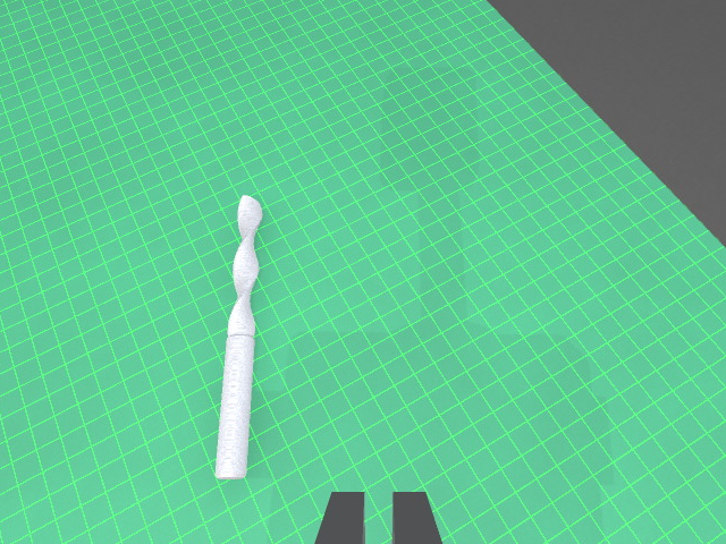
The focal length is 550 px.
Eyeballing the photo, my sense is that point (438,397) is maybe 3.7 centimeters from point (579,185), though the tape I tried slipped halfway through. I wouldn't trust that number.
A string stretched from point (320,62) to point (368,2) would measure 4.6 centimeters.
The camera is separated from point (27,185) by 23.8 centimeters.
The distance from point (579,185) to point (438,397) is 10.6 centimeters.
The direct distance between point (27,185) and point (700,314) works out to 27.2 centimeters.
